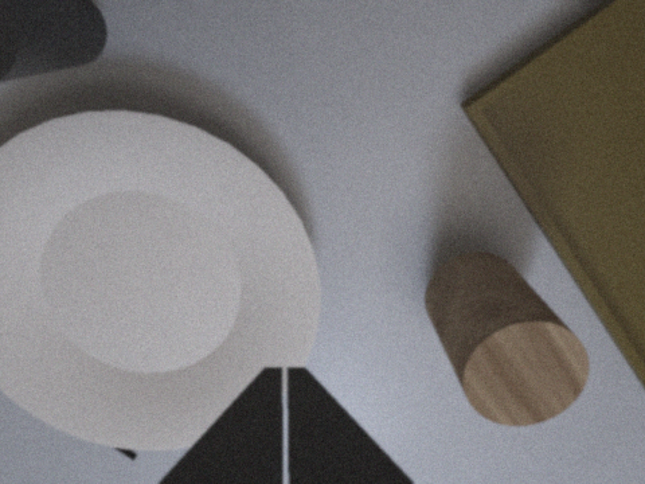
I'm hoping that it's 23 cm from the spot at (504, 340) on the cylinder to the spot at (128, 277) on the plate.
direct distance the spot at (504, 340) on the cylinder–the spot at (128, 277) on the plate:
16 cm
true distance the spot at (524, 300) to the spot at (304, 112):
11 cm
